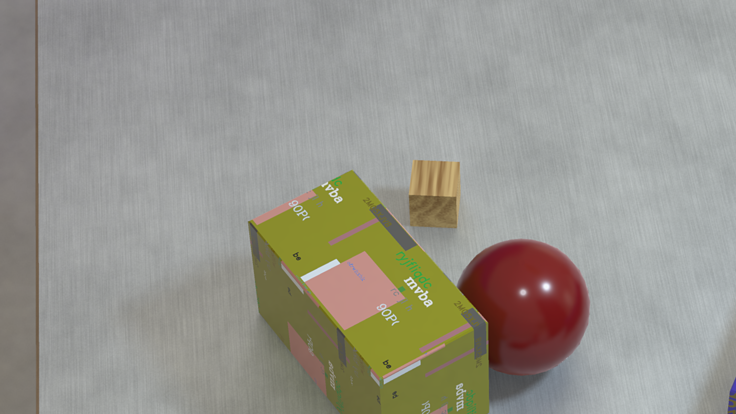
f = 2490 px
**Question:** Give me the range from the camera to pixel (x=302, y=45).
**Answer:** Around 148 centimetres.

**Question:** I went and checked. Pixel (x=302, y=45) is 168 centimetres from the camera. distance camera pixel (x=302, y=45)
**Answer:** 168 centimetres.

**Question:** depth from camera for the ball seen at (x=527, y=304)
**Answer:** Around 143 centimetres.

